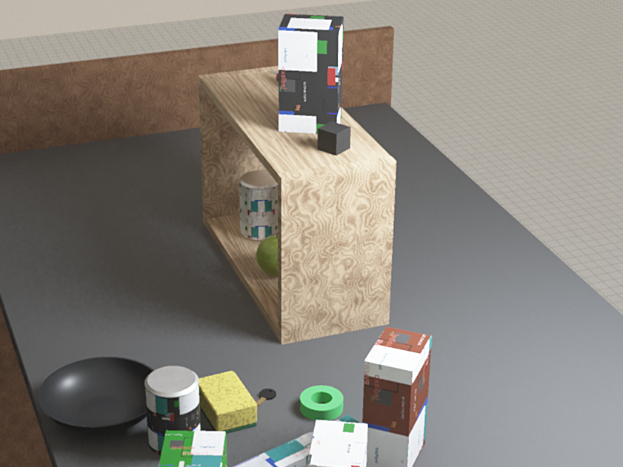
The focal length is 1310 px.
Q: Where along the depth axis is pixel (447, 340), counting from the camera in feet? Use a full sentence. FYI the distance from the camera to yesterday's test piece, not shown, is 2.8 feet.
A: The distance between the lens and pixel (447, 340) is 6.9 feet.
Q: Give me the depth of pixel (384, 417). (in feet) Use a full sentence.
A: The z-distance from the camera to pixel (384, 417) is 5.7 feet.
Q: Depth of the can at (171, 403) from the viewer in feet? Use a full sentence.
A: Along the camera's viewing axis, the can at (171, 403) is 5.8 feet out.
